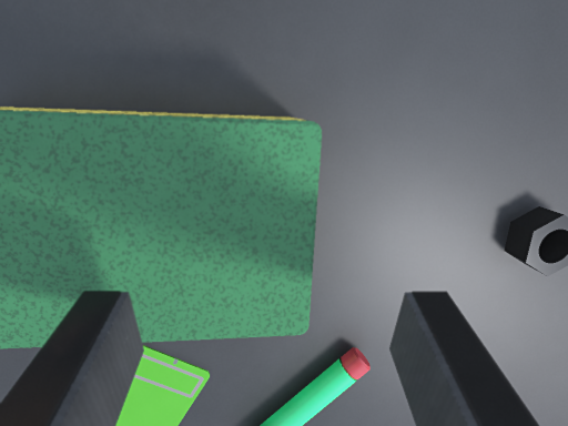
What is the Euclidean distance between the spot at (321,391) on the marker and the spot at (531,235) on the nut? The direct distance between the spot at (321,391) on the marker and the spot at (531,235) on the nut works out to 11.8 cm.
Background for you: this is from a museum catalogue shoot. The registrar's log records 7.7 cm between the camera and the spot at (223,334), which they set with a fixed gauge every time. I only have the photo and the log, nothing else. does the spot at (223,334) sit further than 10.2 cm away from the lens no
